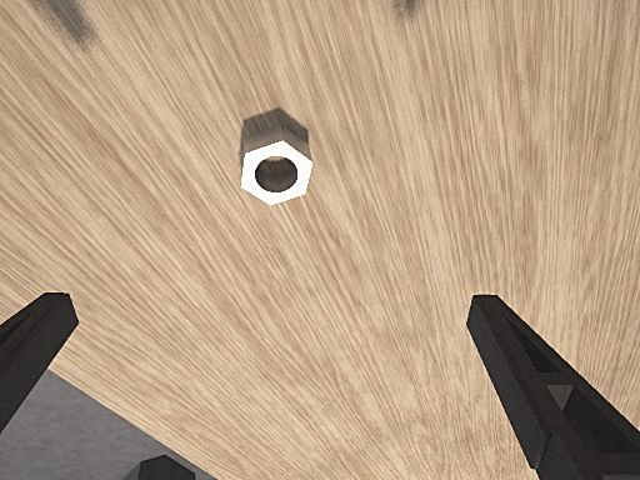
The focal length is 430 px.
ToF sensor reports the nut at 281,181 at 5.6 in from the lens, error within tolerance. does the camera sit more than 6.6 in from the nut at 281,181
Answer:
no
